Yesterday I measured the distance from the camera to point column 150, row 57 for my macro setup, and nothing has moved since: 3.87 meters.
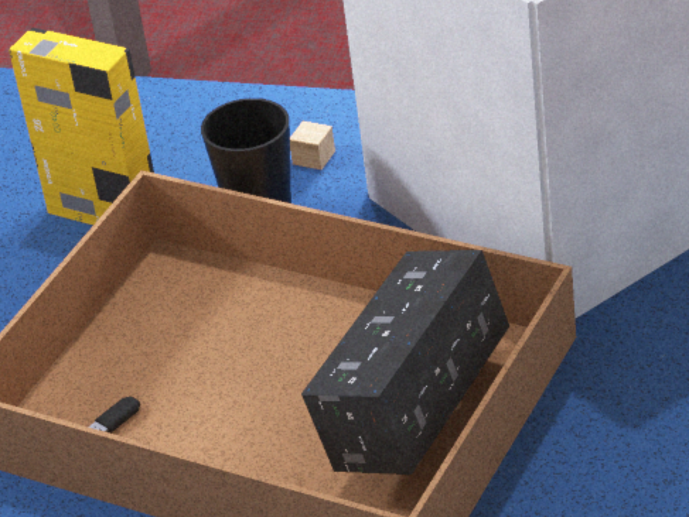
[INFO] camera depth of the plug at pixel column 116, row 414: 1.84 meters.
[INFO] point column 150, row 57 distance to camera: 3.87 meters.
